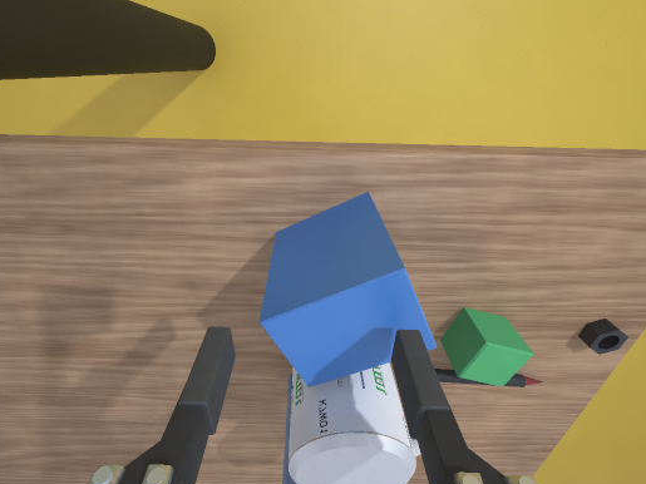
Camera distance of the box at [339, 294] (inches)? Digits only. 5.4
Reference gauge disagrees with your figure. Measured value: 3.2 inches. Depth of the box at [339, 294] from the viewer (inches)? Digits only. 3.2
